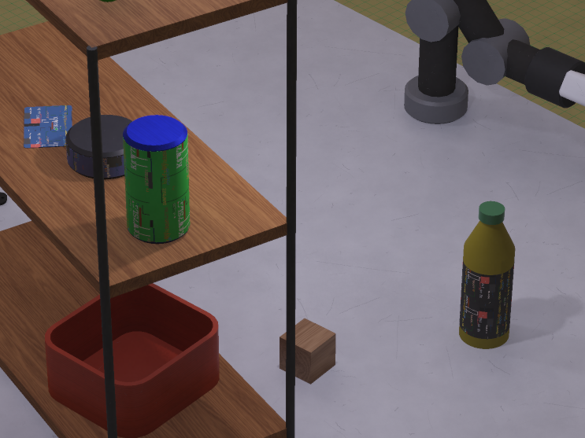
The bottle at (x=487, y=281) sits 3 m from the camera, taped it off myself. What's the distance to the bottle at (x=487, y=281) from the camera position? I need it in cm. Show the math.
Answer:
Depth ~ 300.0 cm, as given
There's nothing to calculate: the depth is 300.0 cm.
